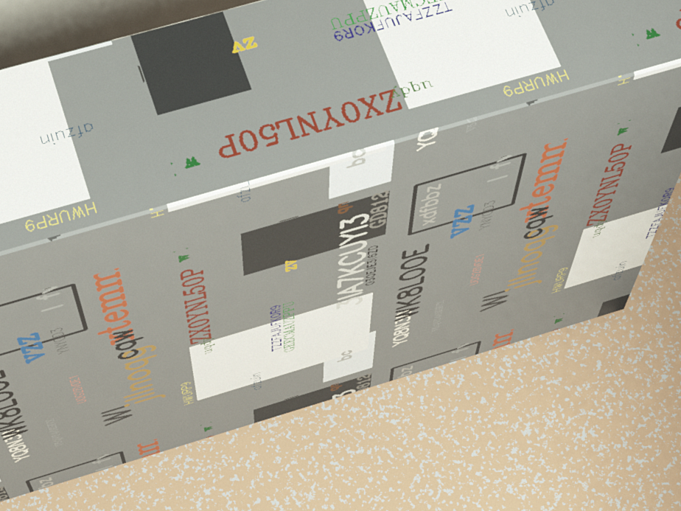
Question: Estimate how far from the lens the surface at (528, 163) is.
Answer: Roughly 483 mm.

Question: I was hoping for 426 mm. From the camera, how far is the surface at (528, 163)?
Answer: Roughly 483 mm.

